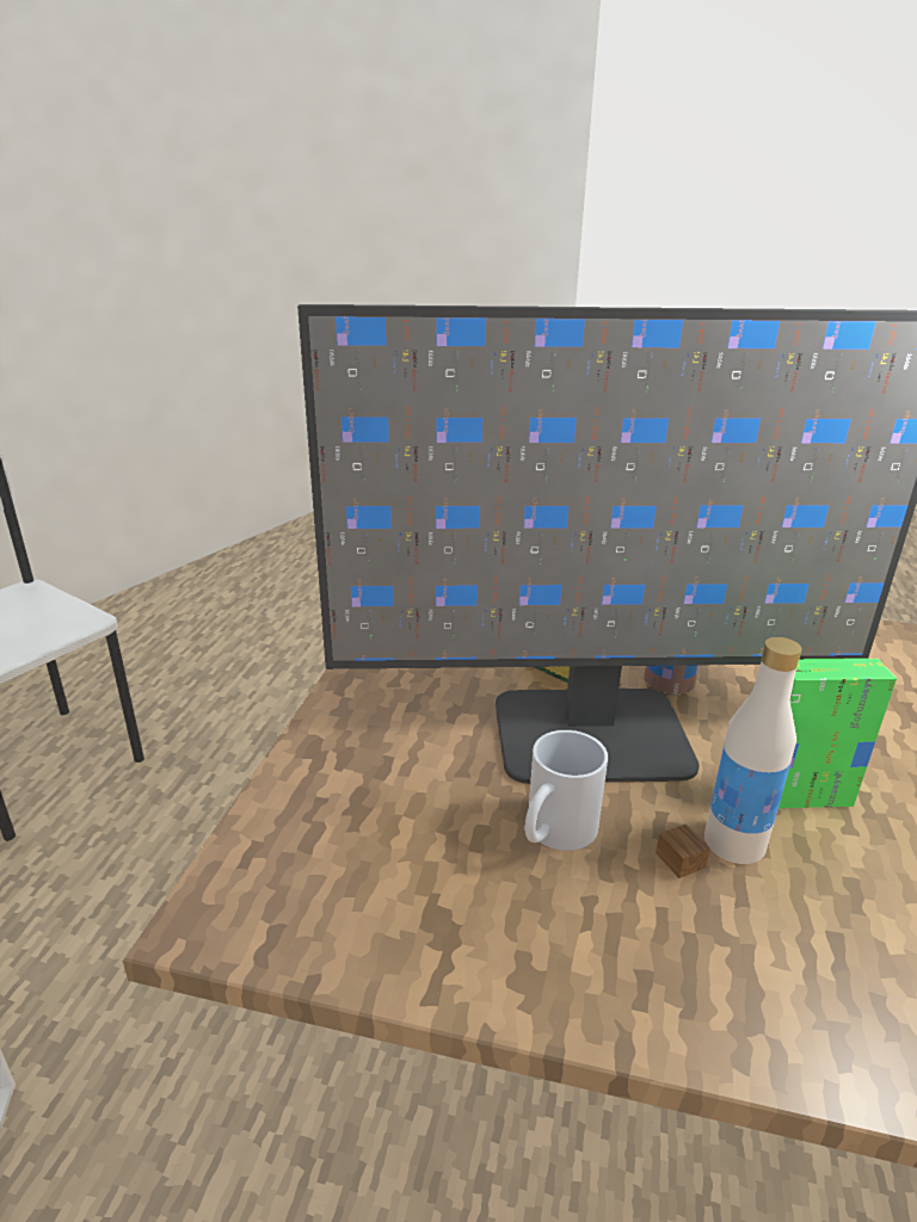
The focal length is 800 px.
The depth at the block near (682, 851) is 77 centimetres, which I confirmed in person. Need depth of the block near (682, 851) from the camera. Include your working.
Depth = 77.0 cm (your figure)
Answer: 77.0 cm
